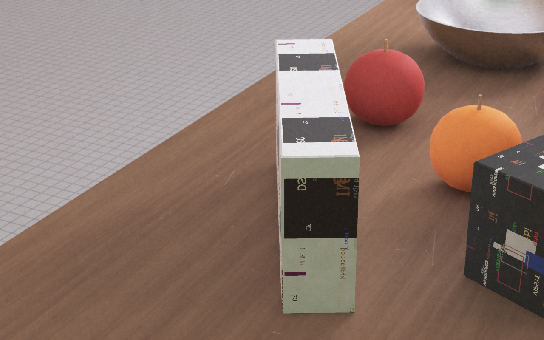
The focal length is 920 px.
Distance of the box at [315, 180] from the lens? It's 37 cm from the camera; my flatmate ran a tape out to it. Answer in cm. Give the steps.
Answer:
Depth = 37.0 cm (as stated)
Answer: 37.0 cm
